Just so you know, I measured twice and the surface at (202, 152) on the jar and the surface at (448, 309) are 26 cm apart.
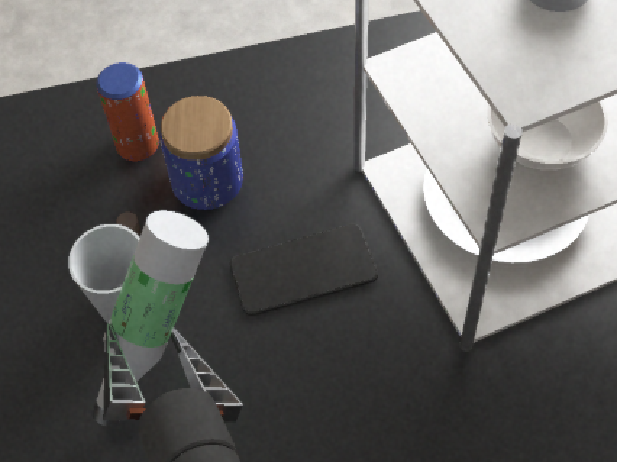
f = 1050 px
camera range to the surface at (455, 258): 99 cm
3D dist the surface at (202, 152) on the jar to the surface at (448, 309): 26 cm
